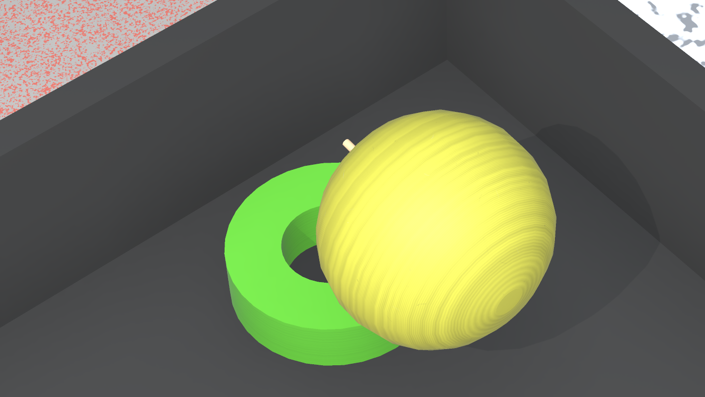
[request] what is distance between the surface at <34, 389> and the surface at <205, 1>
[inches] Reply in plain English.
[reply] The straight-line distance between the surface at <34, 389> and the surface at <205, 1> is 41.6 inches.
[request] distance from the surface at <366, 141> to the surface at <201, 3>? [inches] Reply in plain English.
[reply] Taking depth into account, the surface at <366, 141> and the surface at <201, 3> are 43.2 inches apart.
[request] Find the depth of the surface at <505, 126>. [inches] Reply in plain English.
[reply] The surface at <505, 126> is at a depth of 26.5 inches.
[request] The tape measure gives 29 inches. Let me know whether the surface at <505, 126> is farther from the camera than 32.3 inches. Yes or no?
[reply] No.
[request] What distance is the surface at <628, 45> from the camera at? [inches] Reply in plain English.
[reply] The z-distance from the camera to the surface at <628, 45> is 25.7 inches.
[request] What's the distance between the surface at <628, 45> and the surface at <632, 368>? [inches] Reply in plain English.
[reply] The segment joining the surface at <628, 45> and the surface at <632, 368> has a length of 4.3 inches.
